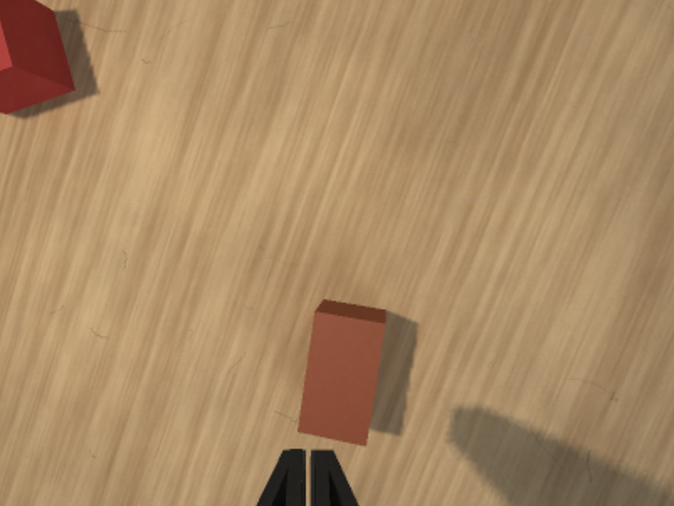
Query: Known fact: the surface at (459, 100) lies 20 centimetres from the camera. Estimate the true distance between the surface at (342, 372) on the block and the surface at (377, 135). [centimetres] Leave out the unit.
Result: 9.9
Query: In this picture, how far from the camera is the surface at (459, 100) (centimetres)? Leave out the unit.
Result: 20
